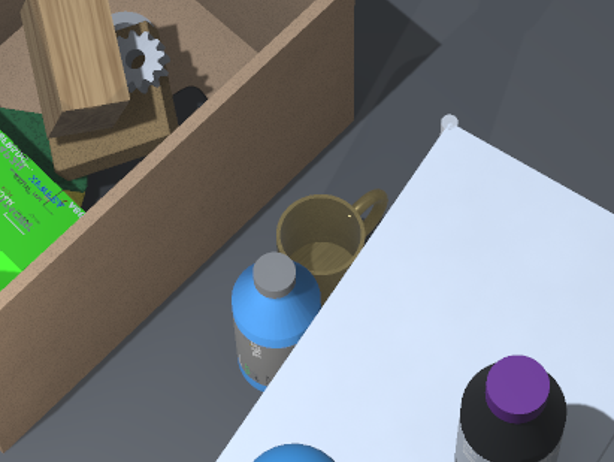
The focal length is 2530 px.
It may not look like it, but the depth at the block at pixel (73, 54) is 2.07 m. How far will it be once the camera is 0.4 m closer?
1.67 m

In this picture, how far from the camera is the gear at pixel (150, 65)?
2.14 m

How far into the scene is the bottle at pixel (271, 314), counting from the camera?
2.04 m

